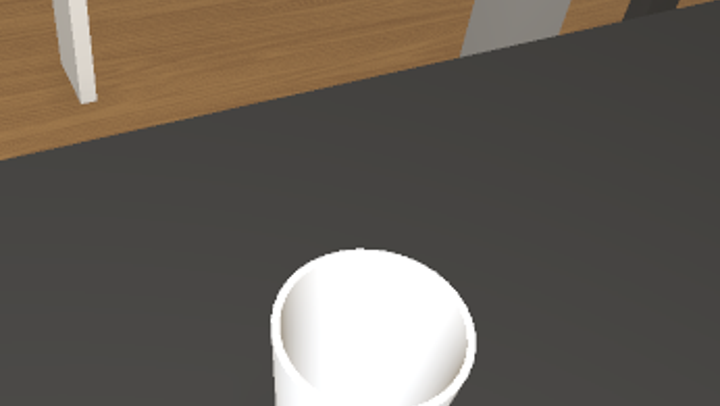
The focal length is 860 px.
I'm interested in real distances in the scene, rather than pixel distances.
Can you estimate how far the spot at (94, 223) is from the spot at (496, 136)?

The distance is about 26.2 centimetres.

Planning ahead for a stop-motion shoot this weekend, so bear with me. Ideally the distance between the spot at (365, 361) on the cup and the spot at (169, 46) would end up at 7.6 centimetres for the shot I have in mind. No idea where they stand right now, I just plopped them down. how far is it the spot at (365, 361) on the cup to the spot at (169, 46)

Somewhere around 179.9 centimetres.

